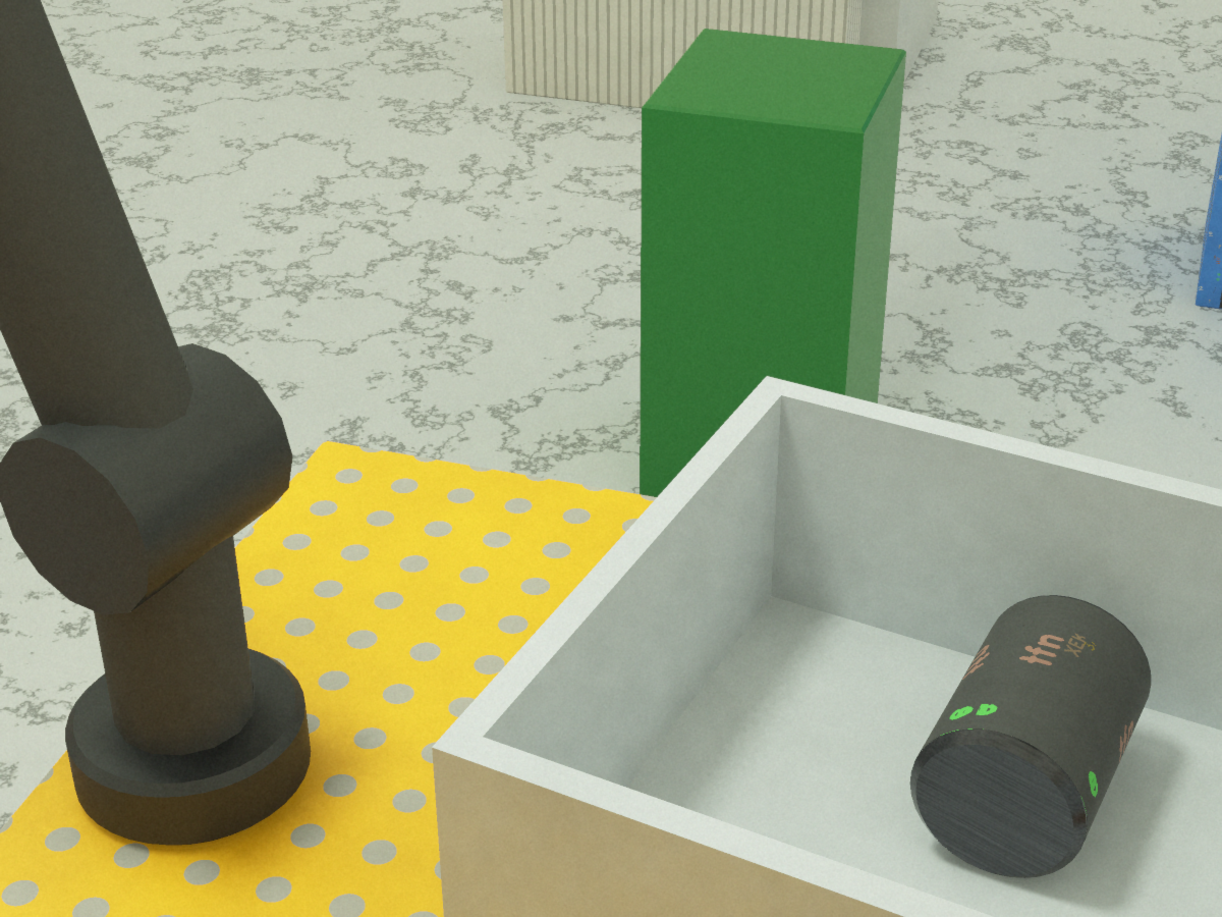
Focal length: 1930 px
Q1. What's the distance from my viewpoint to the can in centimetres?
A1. ~76.5 cm

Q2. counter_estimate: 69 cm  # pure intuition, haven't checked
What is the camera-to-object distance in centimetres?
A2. ~76.5 cm

